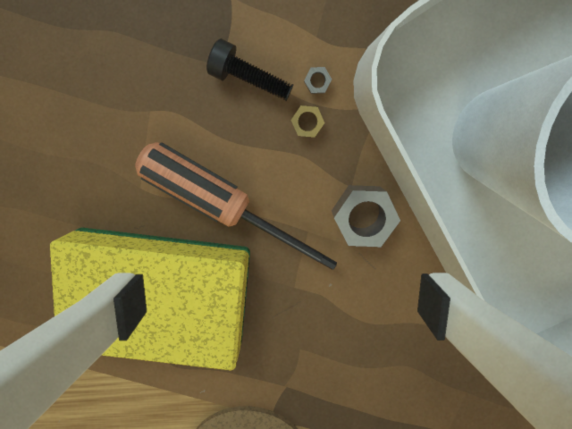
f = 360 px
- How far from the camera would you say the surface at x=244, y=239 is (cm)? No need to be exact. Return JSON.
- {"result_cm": 22}
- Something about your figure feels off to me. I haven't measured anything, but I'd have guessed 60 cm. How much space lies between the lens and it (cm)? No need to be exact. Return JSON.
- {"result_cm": 22}
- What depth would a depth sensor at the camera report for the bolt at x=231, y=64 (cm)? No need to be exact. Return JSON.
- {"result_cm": 18}
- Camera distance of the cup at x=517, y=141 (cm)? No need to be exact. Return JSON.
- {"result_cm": 12}
